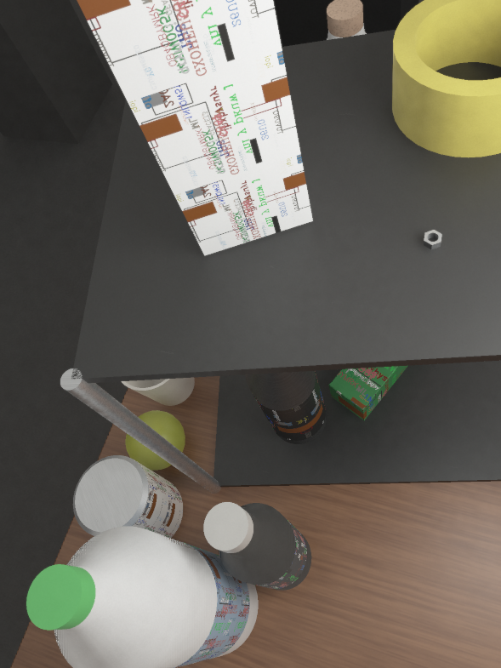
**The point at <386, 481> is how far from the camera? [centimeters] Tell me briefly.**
Around 57.2cm.

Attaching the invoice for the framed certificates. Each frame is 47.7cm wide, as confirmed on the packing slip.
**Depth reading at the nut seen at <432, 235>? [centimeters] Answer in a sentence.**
It's 32.2cm away.

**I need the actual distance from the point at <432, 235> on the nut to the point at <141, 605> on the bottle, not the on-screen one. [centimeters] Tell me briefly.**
27.3cm or so.

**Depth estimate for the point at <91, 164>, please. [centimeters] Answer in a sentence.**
The depth is 189.5cm.

